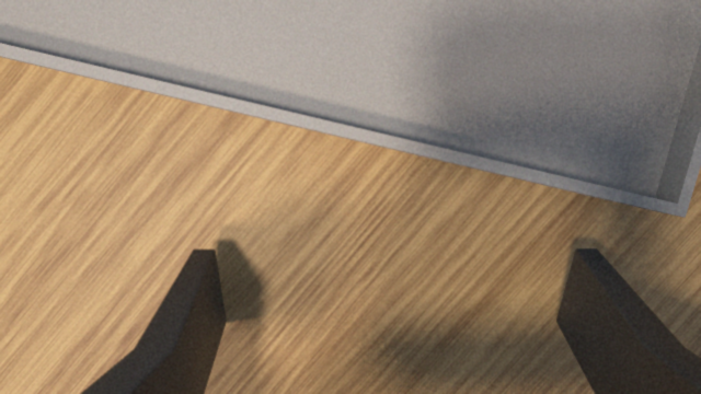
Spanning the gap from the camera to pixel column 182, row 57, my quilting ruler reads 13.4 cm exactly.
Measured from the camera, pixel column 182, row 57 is 13.4 cm away.
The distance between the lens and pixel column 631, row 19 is 13.7 cm.
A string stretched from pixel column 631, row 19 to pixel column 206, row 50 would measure 11.8 cm.
